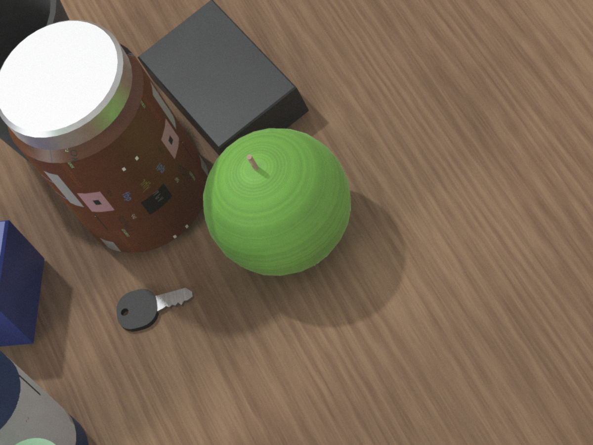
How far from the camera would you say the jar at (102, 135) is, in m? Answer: roughly 0.736 meters
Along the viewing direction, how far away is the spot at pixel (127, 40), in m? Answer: roughly 0.889 meters
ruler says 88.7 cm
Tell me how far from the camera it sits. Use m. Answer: 0.887 meters
